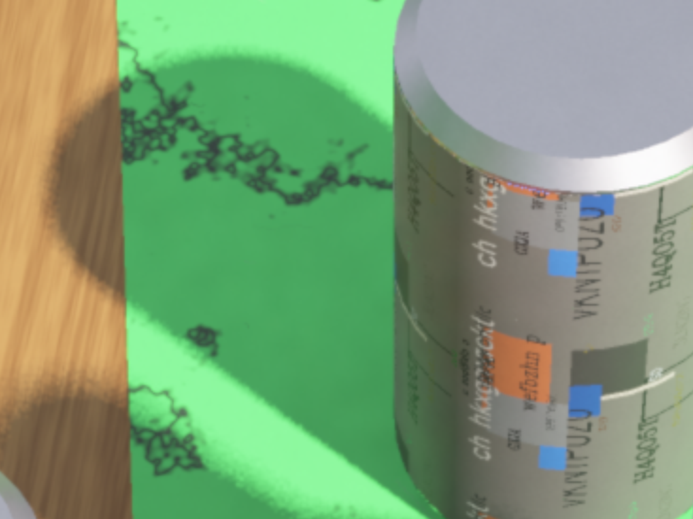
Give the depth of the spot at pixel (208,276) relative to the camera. It's about 32.3 in away.
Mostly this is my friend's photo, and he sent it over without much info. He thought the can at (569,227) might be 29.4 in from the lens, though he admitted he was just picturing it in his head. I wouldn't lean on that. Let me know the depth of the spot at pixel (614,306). Close to 27.9 in.
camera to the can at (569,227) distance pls About 27.1 in from the camera.
